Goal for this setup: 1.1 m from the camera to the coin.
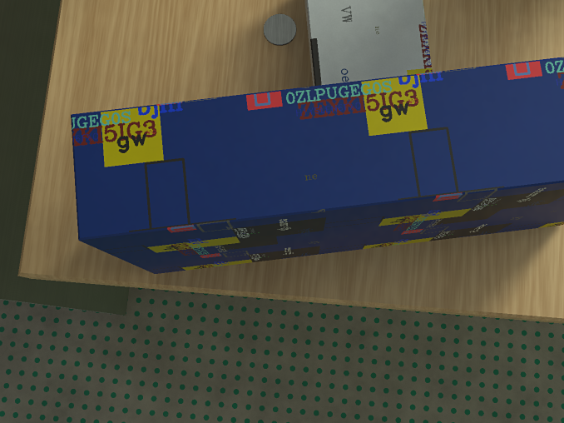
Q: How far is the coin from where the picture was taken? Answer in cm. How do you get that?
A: Real size ≈ 2.1 cm
Endpoints: (264, 29), (295, 29)
Size in pixels = 295 - 264 = 31 px
Focal length ≈ 810 px
Depth = focal length × real size / size in pixels = 810 × 2.1 / 31 = 54.9 cm
